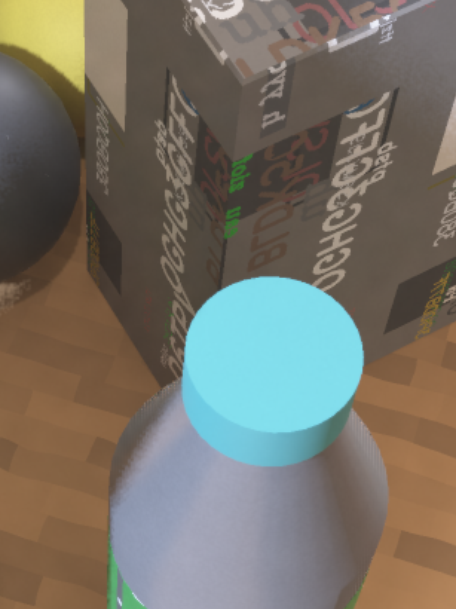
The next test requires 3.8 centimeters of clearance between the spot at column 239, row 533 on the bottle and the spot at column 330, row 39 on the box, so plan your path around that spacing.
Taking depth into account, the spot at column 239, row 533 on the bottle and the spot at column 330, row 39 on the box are 10.1 centimeters apart.
